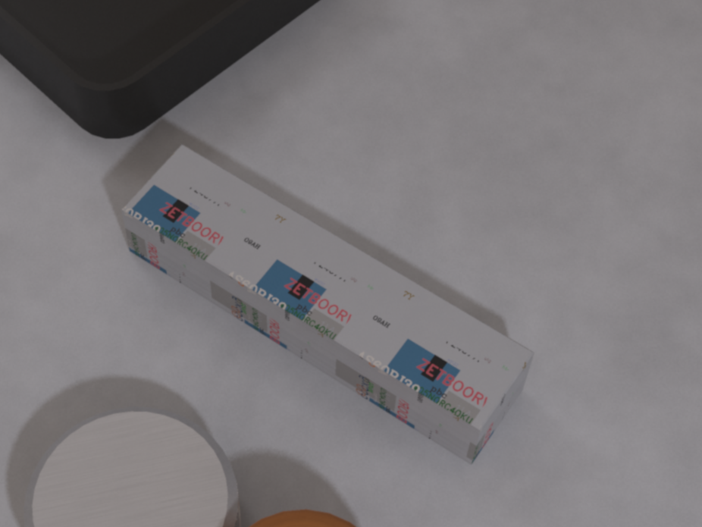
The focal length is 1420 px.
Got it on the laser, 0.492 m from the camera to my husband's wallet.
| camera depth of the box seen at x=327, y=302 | 0.608 m |
